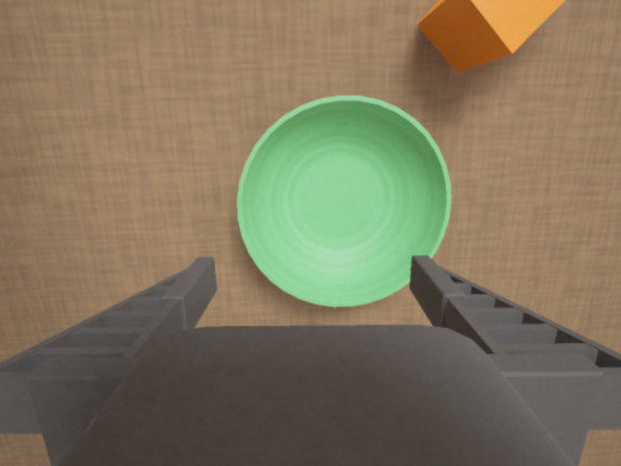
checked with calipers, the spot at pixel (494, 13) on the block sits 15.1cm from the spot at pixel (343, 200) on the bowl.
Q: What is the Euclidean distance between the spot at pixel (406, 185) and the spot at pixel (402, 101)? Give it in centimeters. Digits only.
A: 6.4
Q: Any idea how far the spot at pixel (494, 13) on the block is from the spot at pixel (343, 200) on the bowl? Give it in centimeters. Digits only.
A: 15.1
